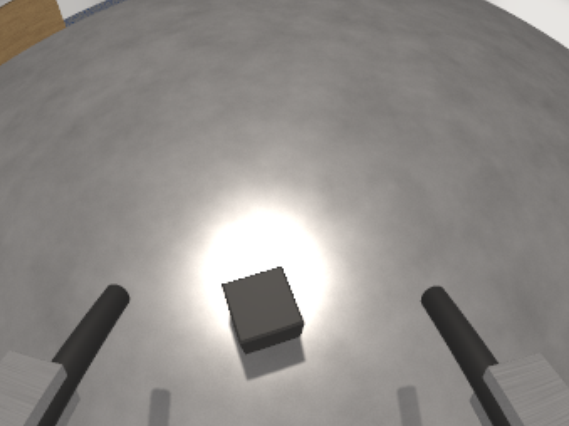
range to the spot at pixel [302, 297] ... 17 cm
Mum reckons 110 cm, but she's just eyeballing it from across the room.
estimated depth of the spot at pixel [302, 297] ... 17 cm
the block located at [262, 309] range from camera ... 13 cm
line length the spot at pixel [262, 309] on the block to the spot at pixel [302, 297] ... 4 cm
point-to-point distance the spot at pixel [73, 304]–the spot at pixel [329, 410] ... 16 cm
